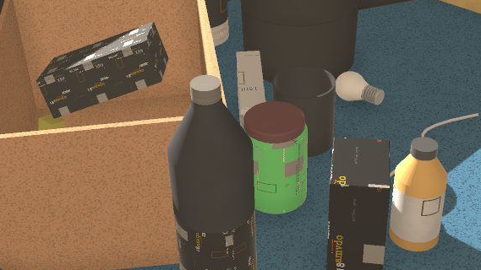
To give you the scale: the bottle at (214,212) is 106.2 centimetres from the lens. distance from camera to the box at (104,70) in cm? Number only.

140.4

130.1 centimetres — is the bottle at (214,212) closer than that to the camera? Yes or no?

Yes.

